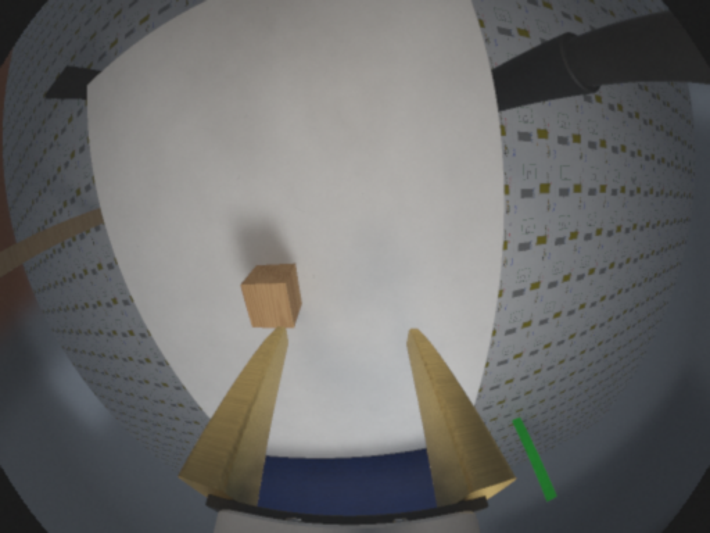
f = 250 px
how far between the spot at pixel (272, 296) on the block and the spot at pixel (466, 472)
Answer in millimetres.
~218 mm.
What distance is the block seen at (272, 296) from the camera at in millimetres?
~238 mm.
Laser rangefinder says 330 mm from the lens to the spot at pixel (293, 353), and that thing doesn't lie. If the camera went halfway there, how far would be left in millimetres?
165 mm.
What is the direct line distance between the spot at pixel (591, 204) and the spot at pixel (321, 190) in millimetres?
~1822 mm.
